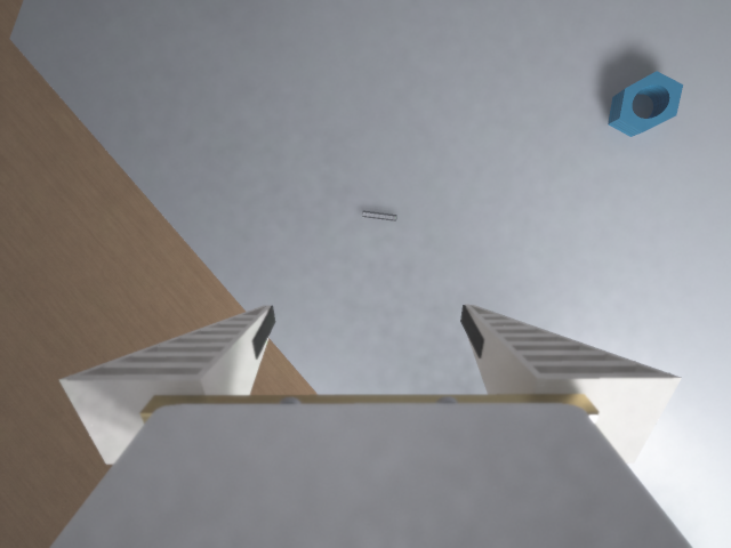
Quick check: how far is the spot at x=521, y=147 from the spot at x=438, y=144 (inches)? 2.6 inches
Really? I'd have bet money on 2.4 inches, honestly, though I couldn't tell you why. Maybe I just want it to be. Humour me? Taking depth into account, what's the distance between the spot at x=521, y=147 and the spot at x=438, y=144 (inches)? 2.6 inches
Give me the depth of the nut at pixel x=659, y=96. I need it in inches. 8.2 inches
